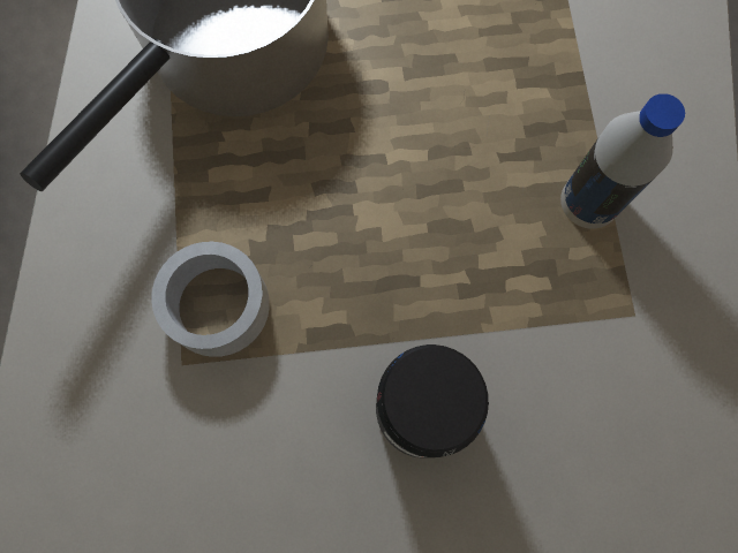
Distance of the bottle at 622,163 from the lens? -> The depth is 570mm.
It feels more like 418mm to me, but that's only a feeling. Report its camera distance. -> Around 570mm.
